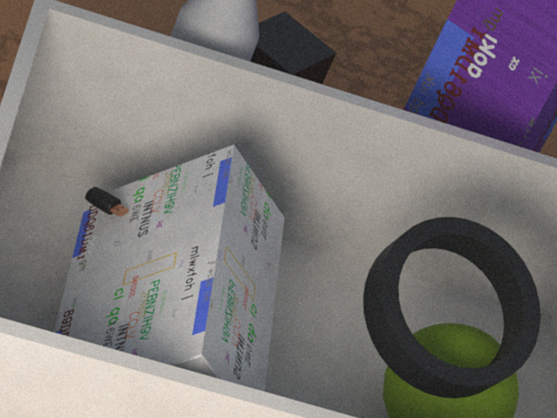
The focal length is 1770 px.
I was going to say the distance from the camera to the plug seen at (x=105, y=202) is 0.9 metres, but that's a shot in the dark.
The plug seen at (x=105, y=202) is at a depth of 0.98 metres.
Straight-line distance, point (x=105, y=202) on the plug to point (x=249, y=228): 0.08 metres.
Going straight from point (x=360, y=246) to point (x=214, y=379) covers 0.28 metres.
